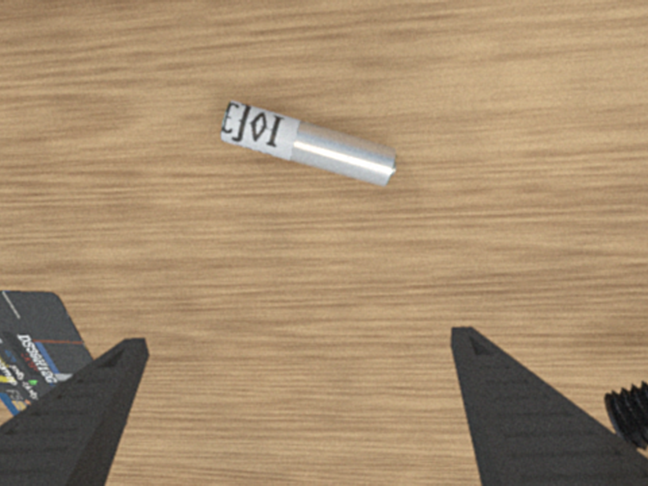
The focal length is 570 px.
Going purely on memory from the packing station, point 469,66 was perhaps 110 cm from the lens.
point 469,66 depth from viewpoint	13.5 cm.
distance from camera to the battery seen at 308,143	14.3 cm.
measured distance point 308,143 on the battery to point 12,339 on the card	15.7 cm.
